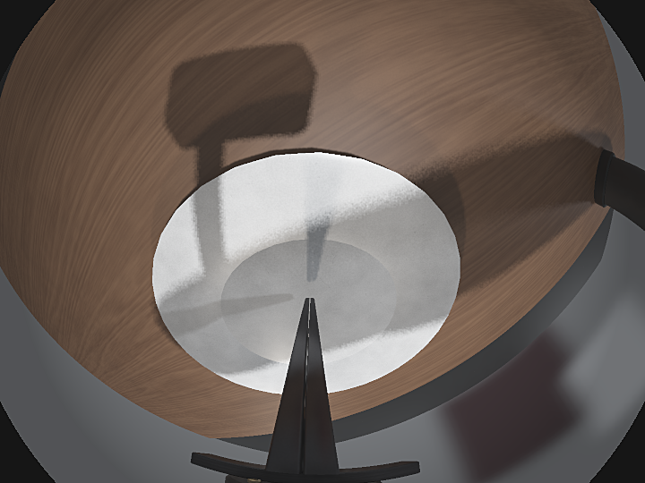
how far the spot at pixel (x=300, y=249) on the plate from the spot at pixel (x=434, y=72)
13.3 centimetres.
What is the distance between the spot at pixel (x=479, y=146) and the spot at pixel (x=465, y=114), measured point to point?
2.4 centimetres.
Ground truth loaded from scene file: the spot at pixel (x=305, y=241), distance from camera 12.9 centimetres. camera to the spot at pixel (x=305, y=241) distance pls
12.9 centimetres.
